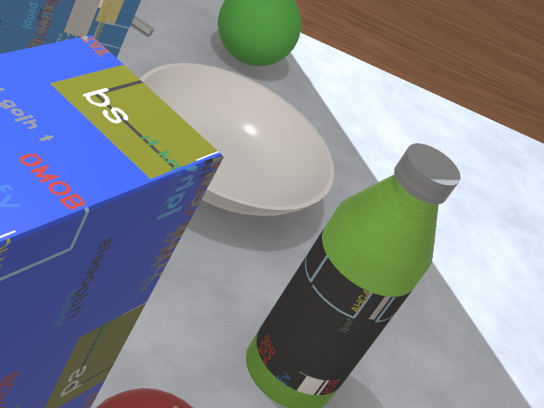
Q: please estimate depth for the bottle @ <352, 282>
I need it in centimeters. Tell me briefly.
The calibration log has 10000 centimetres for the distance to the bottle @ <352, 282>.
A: About 50.7 centimetres, going by the photo. Is 10000 centimetres a typo?
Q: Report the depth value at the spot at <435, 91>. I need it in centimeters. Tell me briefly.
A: Roughly 242.8 centimetres.
